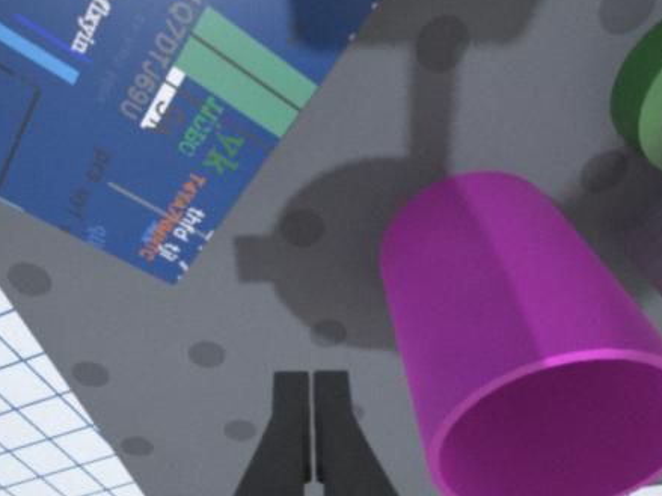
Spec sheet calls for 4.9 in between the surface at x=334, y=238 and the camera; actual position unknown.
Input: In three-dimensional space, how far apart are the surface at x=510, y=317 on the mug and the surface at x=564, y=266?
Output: 1.1 in.
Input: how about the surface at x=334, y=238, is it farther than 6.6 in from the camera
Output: Yes.
